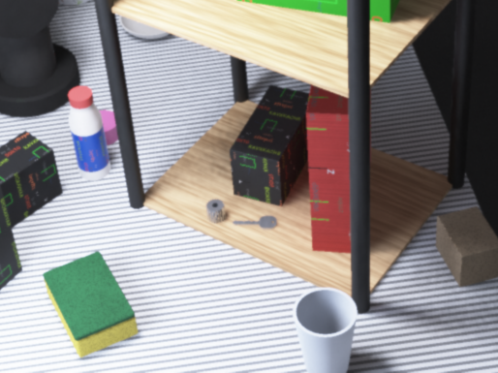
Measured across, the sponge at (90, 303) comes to 0.08 m.
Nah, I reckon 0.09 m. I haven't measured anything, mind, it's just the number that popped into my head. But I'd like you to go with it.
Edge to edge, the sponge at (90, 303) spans 0.08 m.
